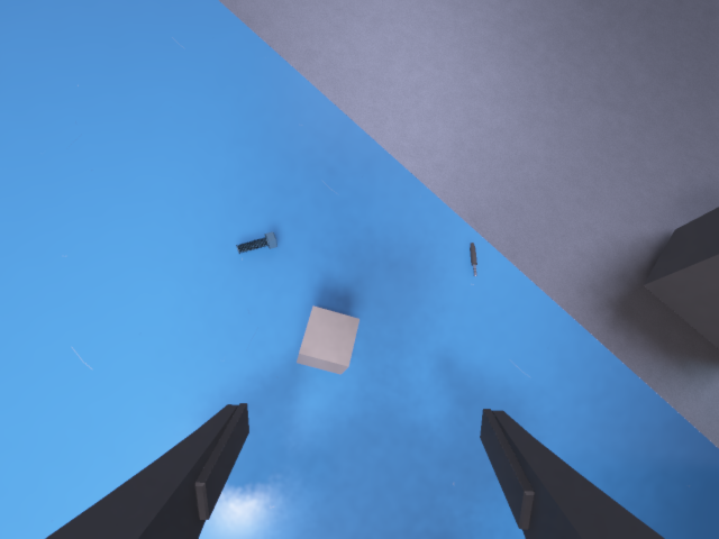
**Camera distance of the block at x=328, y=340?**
11.5 inches

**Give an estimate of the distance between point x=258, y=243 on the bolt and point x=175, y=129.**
6.8 inches

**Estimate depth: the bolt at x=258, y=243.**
13.8 inches

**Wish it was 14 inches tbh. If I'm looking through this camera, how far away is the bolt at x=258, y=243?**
13.8 inches

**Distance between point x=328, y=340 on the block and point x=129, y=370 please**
6.4 inches

